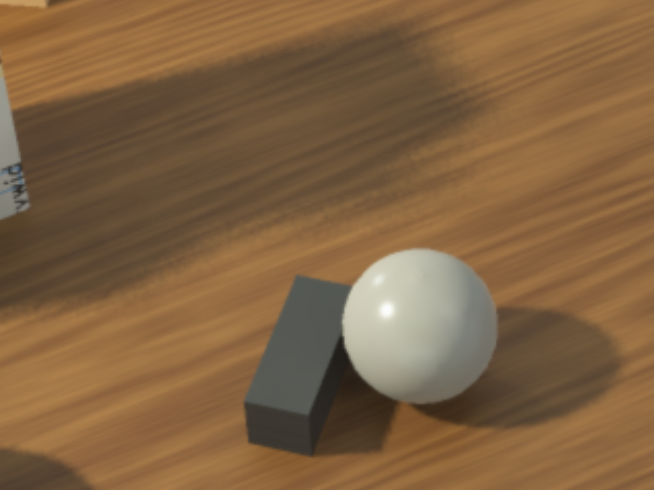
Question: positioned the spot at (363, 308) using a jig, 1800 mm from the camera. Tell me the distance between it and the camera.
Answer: 1800 mm

